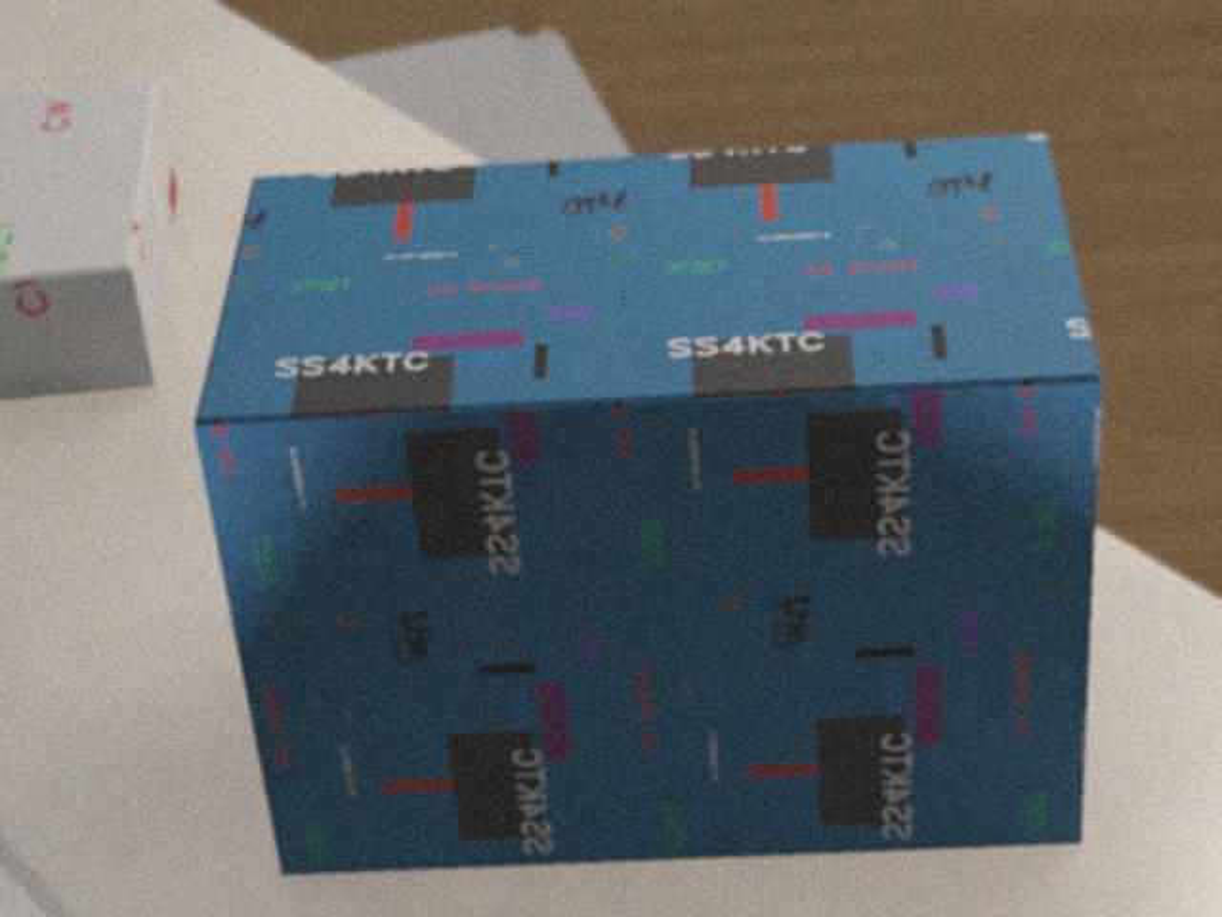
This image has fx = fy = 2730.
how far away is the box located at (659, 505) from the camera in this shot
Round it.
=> ~37 centimeters
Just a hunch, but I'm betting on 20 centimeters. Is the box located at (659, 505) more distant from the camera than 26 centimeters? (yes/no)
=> yes
